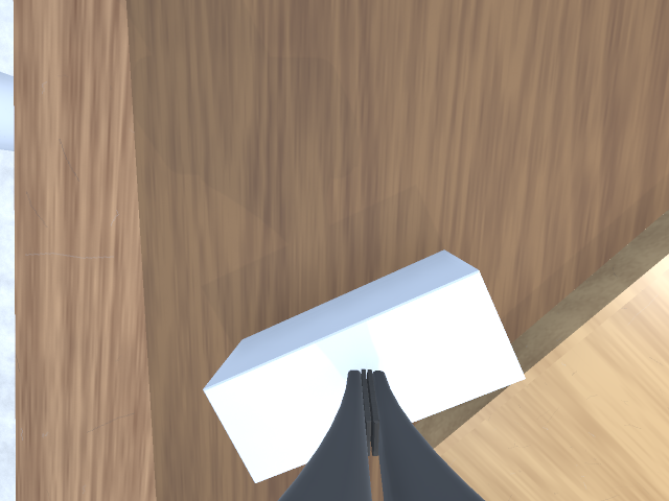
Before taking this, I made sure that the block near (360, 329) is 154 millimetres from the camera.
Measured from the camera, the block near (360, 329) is 154 millimetres away.
